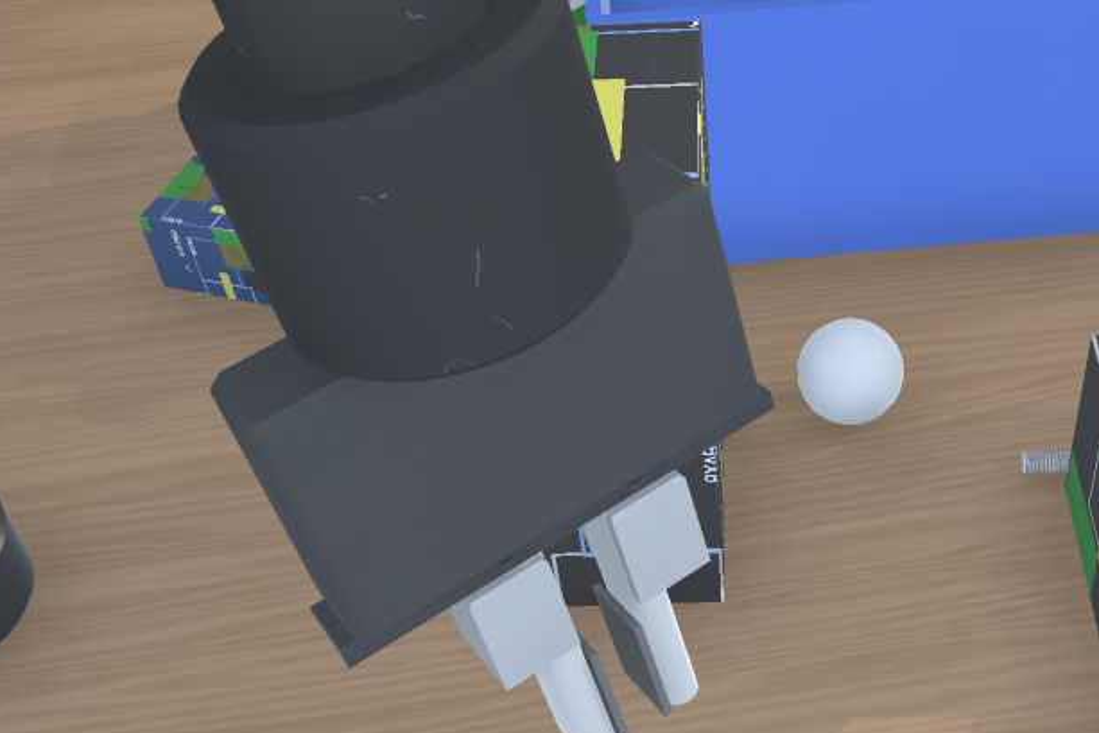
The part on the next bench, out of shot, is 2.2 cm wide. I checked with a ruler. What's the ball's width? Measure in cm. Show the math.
Depth ≈ 57.3 cm
Edge pixels: (798, 371), (902, 371)
Apparent span = 902 - 798 = 104 px
Focal length ≈ 1560 px
Physical span = depth × apparent span / focal length = 57.3 × 104 / 1560 = 3.8 cm
